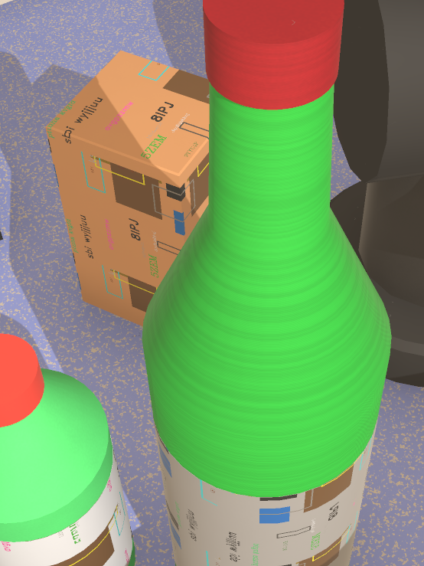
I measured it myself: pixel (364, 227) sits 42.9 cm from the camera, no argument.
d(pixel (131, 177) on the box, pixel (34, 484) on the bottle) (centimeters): 13.8
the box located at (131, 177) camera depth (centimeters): 38
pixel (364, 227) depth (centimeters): 42.9
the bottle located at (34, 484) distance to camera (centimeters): 29.2
